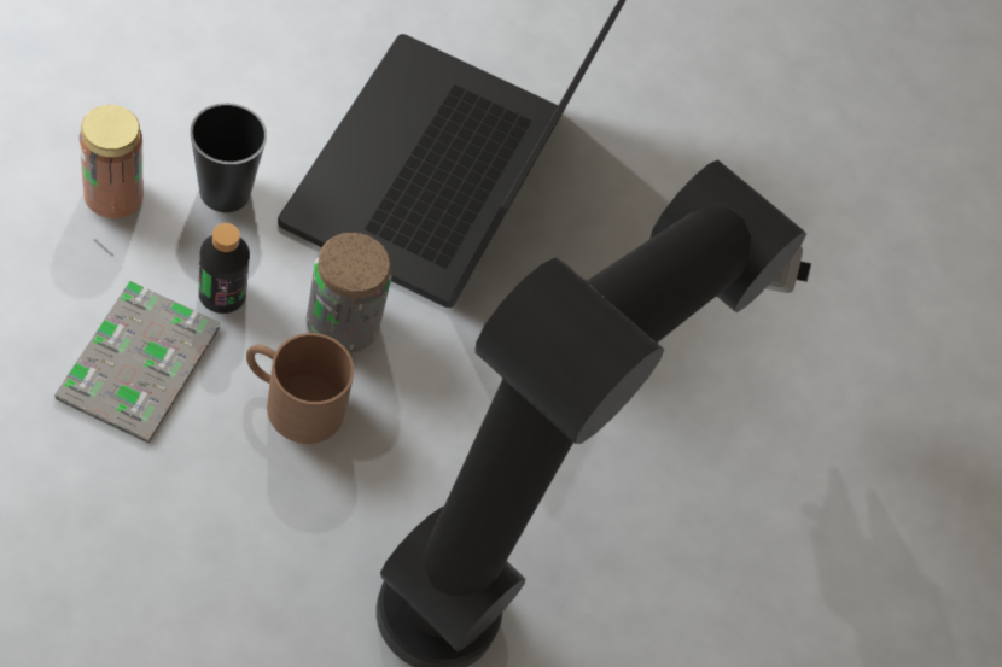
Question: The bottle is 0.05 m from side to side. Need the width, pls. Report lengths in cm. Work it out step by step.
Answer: True span ~ 5.0 cm (from the question)
There's nothing to calculate: the width is 5.0 cm.
